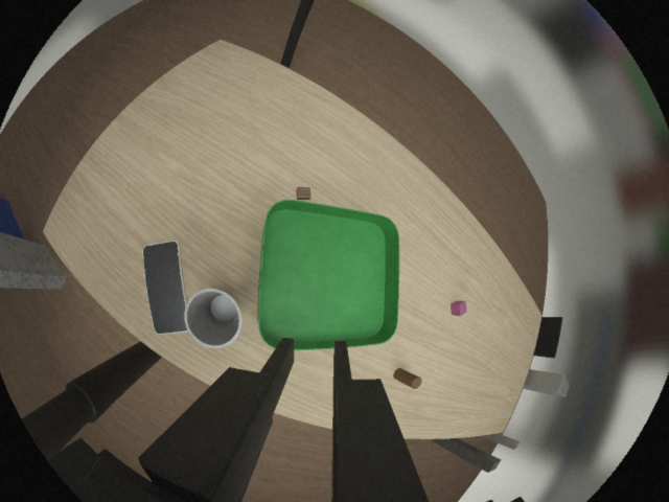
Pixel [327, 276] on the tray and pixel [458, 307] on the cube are 13in apart.
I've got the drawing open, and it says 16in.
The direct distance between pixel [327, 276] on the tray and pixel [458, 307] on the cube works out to 16in.
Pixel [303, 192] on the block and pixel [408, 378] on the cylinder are 19in apart.
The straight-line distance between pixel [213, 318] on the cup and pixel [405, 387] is 20in.
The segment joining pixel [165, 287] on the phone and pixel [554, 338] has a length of 124in.
